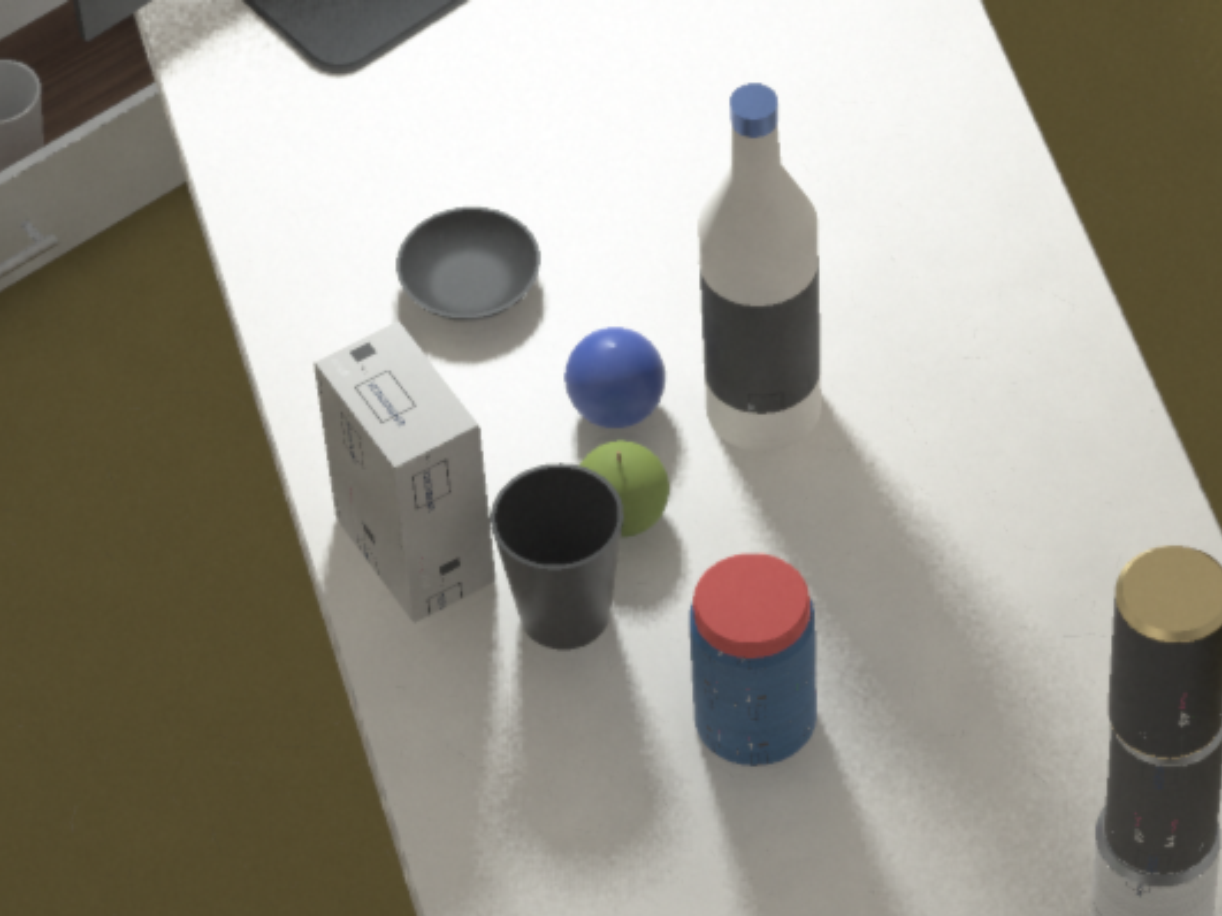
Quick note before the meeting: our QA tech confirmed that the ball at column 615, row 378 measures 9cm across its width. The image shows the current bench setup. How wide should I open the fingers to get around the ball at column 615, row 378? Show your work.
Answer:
True size = 9.0 cm, as given
No estimate is needed, so the answer is 9.0 cm.
